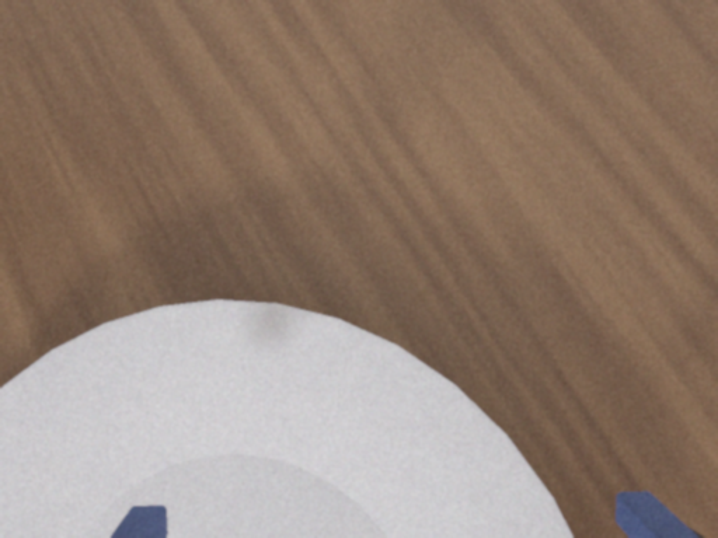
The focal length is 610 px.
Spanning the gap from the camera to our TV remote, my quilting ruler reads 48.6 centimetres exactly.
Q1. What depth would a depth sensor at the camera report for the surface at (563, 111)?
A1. ~19 centimetres

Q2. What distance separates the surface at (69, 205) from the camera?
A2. ~21.4 centimetres

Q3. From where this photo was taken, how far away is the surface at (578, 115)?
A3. ~18.9 centimetres

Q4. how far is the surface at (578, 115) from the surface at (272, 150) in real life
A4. ~9.8 centimetres

